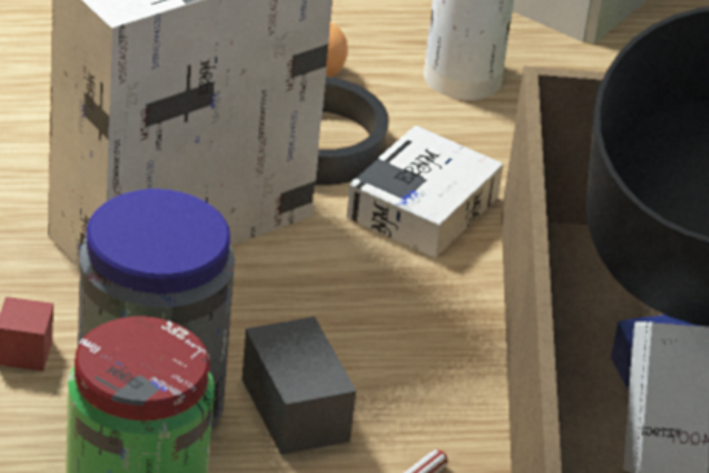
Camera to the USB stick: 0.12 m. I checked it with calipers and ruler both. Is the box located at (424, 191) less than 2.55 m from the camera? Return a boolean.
True
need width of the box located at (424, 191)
0.08 m.
